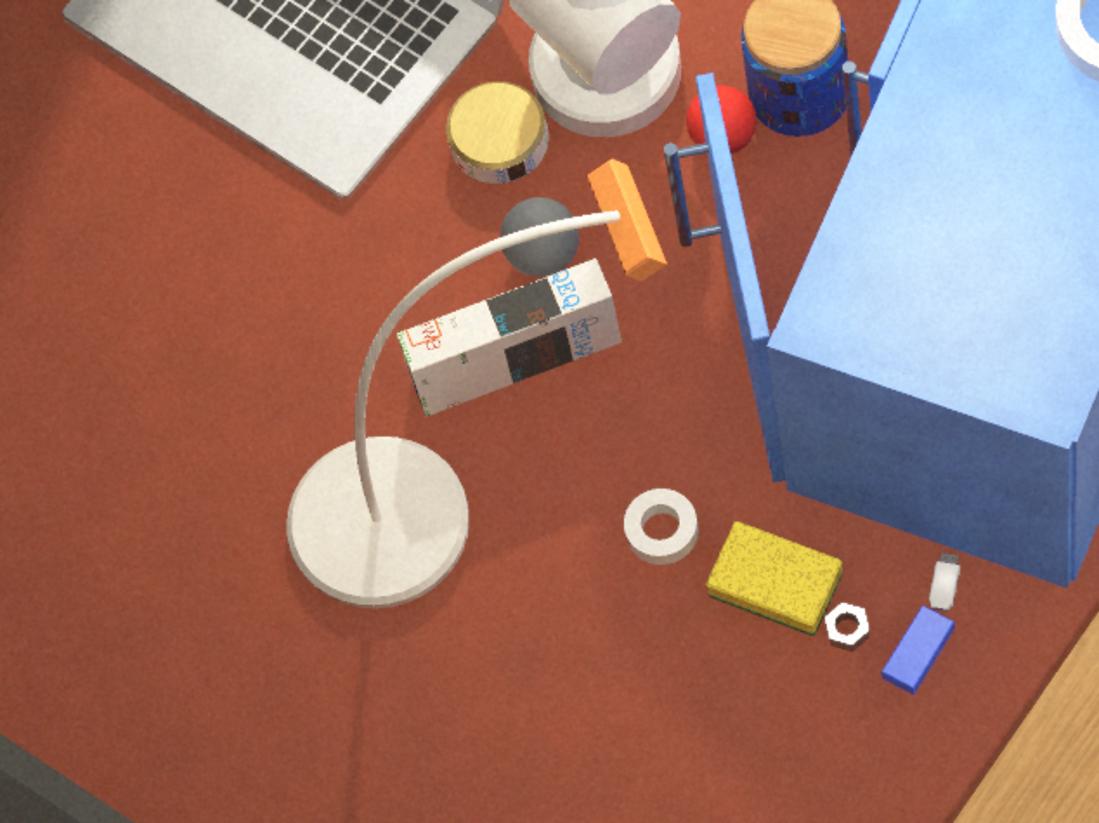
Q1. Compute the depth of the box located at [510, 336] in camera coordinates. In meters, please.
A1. About 3.52 m

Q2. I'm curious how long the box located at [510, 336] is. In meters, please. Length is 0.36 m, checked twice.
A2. 0.36 m

